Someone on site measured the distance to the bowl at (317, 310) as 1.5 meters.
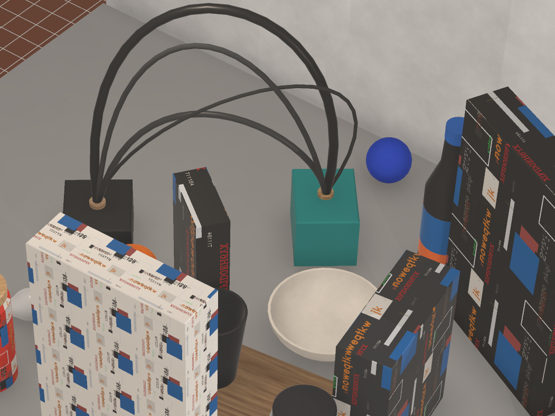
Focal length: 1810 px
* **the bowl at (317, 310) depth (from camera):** 1.5 meters.
